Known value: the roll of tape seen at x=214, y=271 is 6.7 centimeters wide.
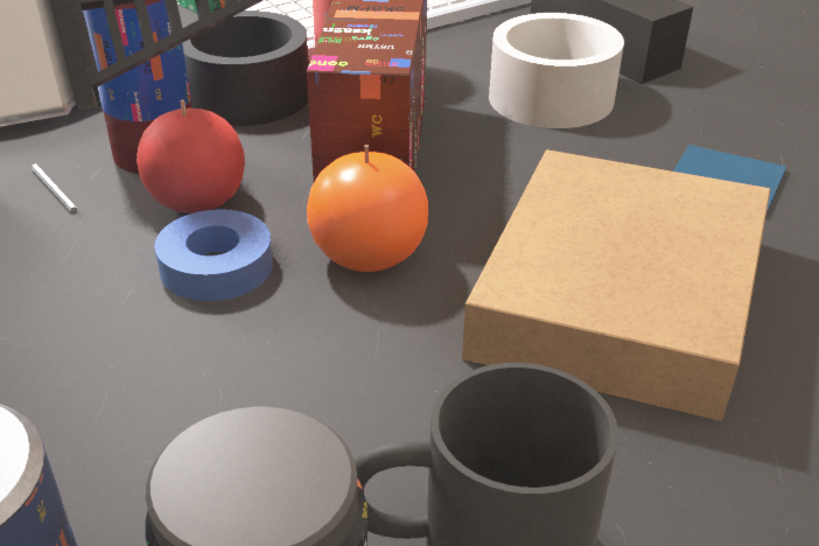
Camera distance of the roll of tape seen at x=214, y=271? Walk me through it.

Real span: about 6.7 cm (as stated)
Edges: (156, 255), (271, 255)
Span in pixels = 271 - 156 = 115 px
Focal length: about 990 px
Depth = focal length * real span / span in pixels = 990 * 6.7 / 115 = 57.7 cm
